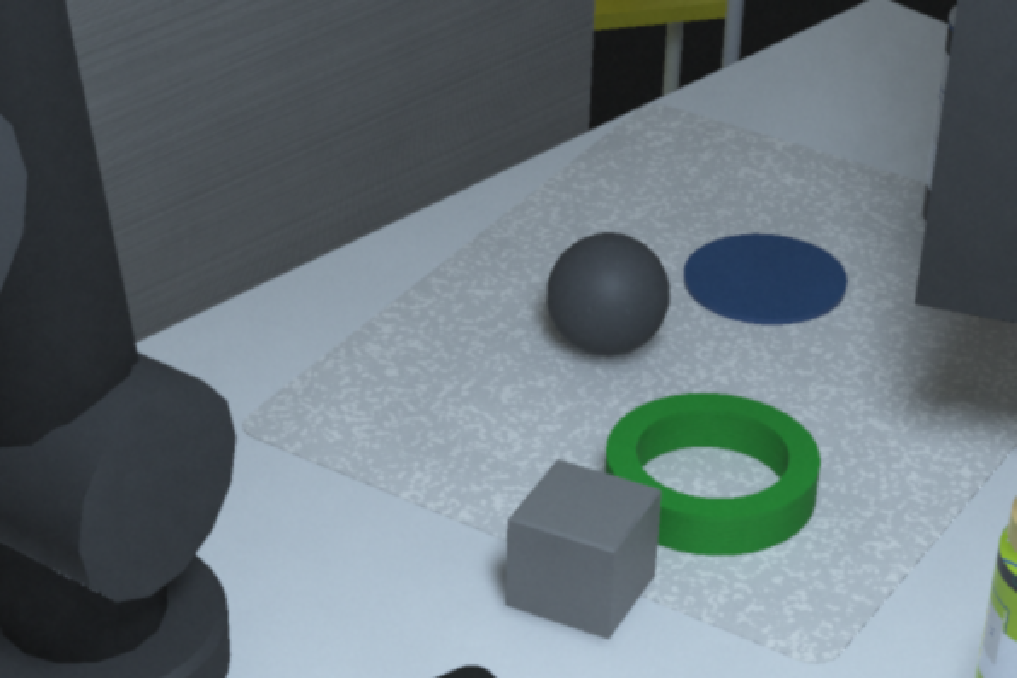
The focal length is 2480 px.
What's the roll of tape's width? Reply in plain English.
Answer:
Around 10.1 cm, I'd say.
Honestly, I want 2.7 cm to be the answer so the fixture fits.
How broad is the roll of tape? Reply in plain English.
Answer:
About 10.1 cm.
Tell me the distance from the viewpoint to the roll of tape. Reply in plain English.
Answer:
About 127.3 cm from the camera.
